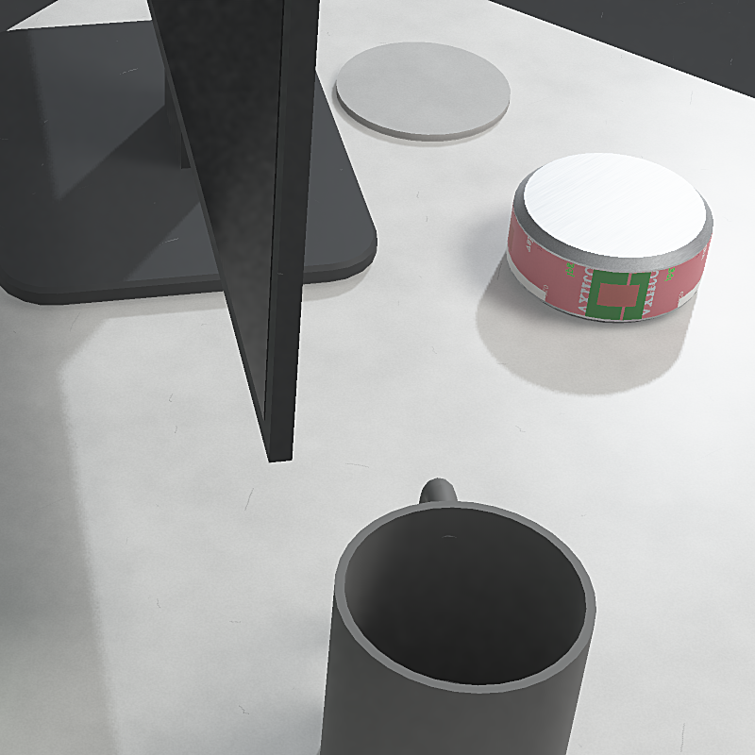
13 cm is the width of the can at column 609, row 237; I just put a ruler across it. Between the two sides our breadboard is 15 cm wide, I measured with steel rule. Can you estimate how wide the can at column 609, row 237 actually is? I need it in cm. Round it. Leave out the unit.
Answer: 13
